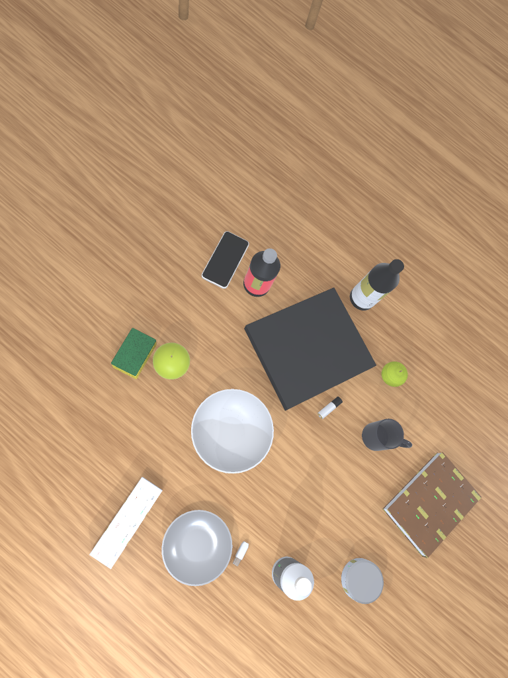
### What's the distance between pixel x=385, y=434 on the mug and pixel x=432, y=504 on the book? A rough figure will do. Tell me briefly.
approx 18 centimetres

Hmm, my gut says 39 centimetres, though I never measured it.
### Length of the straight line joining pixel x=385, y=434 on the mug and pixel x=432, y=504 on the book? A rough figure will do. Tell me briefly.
It comes to 18 centimetres.

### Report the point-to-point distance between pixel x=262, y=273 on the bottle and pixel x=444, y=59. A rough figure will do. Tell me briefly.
~104 centimetres

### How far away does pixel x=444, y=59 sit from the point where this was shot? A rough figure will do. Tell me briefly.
I'd estimate 152 centimetres.

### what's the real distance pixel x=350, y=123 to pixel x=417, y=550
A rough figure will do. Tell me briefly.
About 114 centimetres apart.

